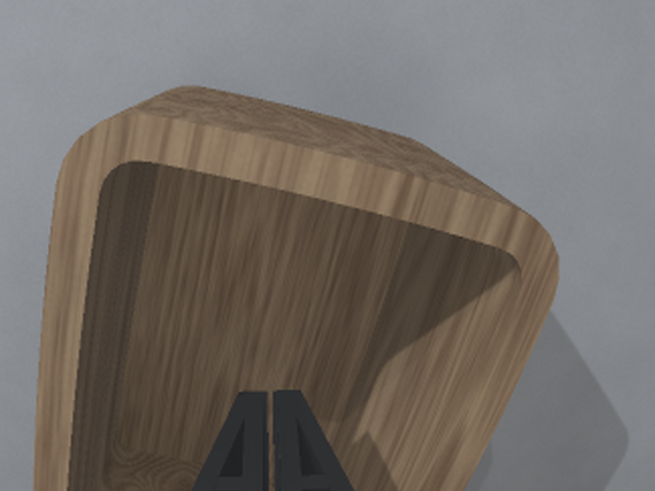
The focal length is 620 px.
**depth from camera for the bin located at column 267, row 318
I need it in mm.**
160 mm.

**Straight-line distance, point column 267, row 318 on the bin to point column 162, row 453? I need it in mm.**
53 mm.

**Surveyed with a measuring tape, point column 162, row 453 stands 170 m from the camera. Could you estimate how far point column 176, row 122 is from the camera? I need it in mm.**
79 mm.

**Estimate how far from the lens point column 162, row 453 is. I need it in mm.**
I think there's been a mix-up: it looks like 169 mm, not 170 m.

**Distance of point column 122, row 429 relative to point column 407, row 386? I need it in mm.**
87 mm.

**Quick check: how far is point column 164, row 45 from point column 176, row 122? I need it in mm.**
70 mm.

